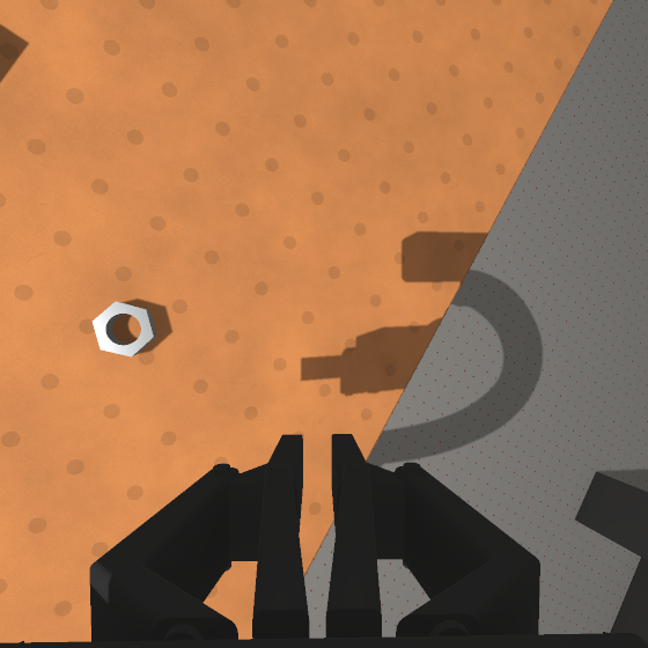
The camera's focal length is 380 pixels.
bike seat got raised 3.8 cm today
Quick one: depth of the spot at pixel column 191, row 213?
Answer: about 21.6 cm
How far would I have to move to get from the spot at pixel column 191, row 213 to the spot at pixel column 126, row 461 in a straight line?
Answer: about 14.3 cm
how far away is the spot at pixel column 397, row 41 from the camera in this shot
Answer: about 25.1 cm
